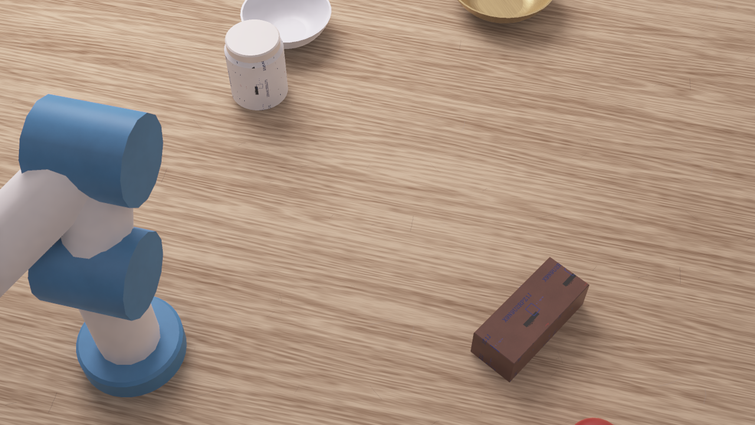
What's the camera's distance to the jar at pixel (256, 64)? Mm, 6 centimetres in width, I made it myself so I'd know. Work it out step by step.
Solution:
Physical size = 6.0 cm (as stated)
Opposite edges: (227, 69), (284, 60)
Size in the image = √((284 − 227)² + (69 − 60)²) = 58 px
Focal length ≈ 920 px
Depth = focal length × physical size / size in the image = 920 × 6.0 / 58 = 95.2 cm
